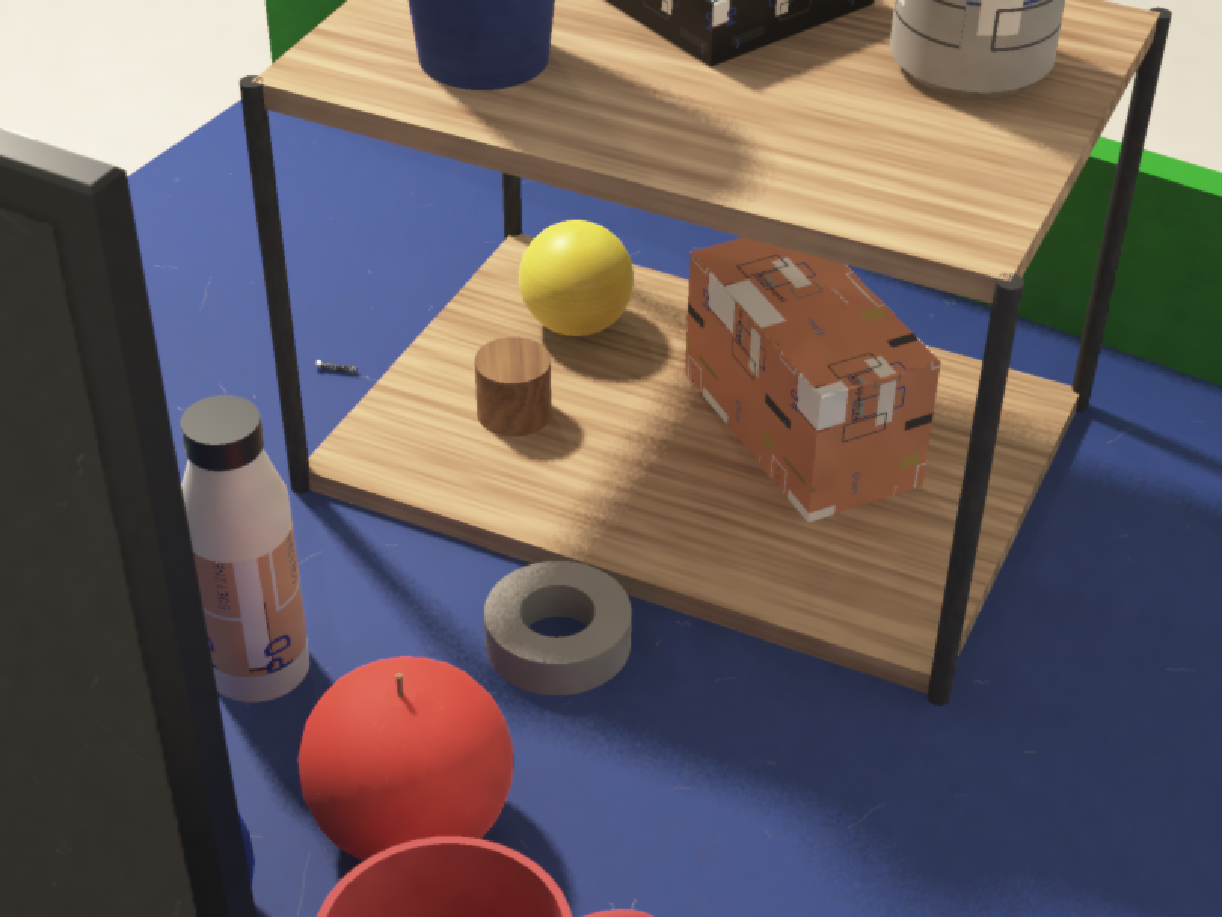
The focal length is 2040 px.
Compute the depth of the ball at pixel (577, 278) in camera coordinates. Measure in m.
0.981 meters.

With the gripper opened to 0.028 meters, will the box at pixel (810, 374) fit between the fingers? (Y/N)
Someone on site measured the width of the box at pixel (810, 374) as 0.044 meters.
N.

